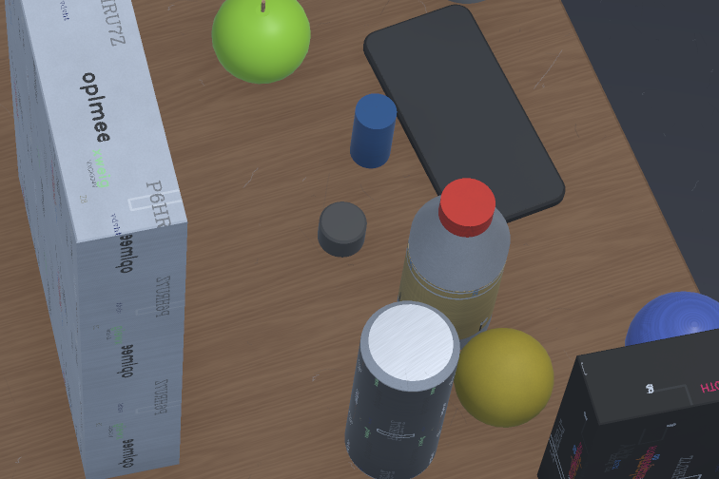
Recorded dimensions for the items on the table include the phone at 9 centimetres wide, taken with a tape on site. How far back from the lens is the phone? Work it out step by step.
Physical size ≈ 9.0 cm, as given
Opposite edges: (413, 146), (514, 91)
Size in the image = sqrt((514 - 413)^2 + (146 - 91)^2) = 115 px
Focal length ≈ 2710 px
Depth = focal length * physical size / size in the image = 2710 * 9.0 / 115 = 212.1 cm
